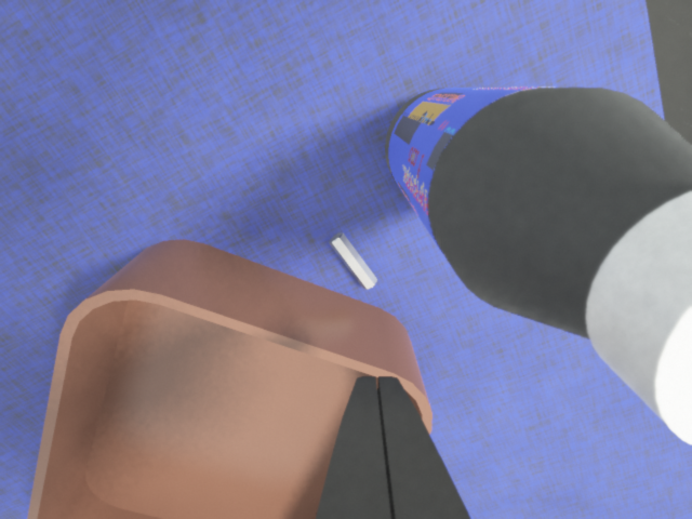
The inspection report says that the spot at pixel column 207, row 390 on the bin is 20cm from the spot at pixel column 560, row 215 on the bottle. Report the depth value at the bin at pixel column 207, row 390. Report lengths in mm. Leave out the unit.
209
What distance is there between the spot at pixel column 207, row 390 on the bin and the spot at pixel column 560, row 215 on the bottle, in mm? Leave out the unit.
200
